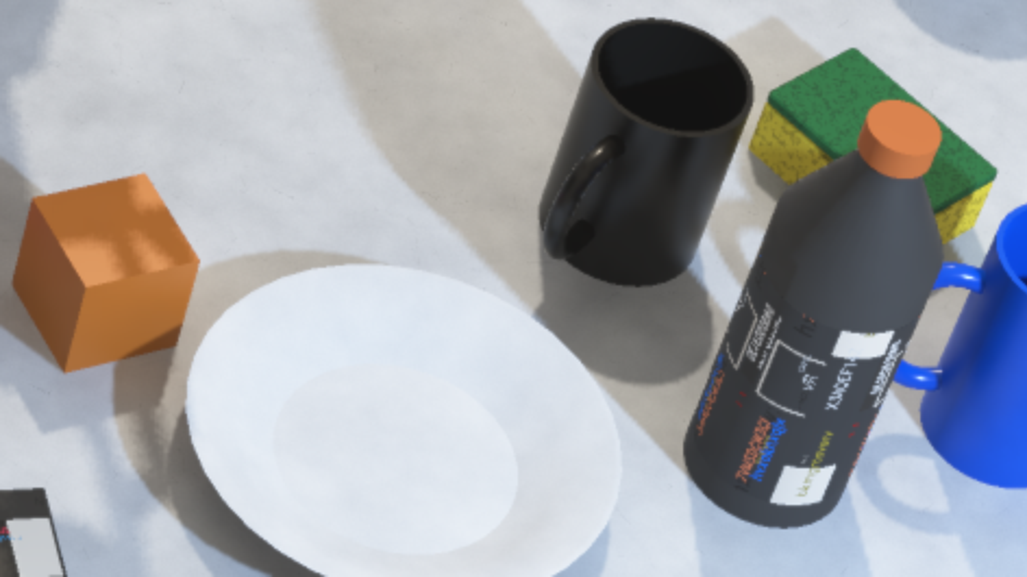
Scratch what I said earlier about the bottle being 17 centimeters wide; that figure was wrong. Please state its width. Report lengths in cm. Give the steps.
Depth ≈ 176.2 cm
Edge pixels: (747, 277), (905, 345)
Apparent span = sqrt((905 - 747)^2 + (345 - 277)^2) = 172 px
Focal length ≈ 4450 px
Real span = depth * apparent span / focal length = 176.2 * 172 / 4450 = 6.8 cm
